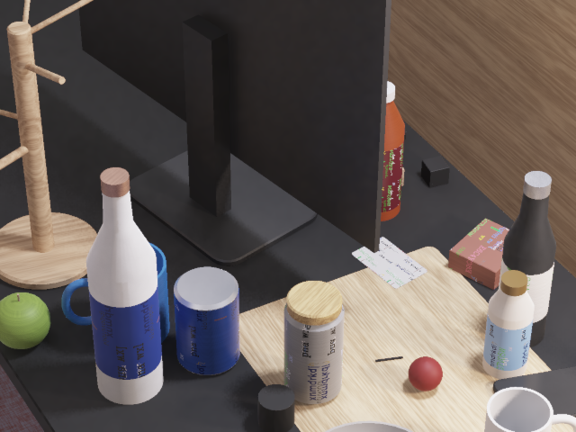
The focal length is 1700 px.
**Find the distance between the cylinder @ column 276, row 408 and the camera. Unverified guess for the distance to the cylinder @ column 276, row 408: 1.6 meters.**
1.88 meters

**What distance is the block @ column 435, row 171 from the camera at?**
2.23 meters

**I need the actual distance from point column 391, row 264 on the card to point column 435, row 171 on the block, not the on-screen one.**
0.17 meters

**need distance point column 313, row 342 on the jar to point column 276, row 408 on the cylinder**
0.08 meters

